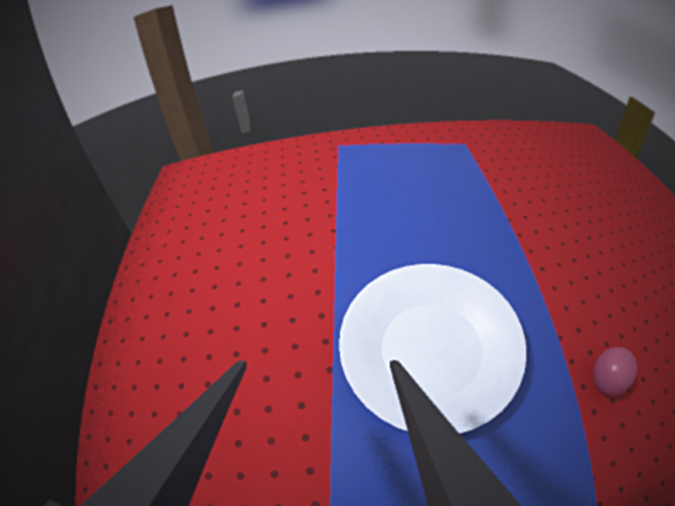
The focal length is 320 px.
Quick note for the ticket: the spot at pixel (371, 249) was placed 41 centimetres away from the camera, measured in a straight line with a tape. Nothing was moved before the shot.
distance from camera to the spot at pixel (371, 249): 41 centimetres
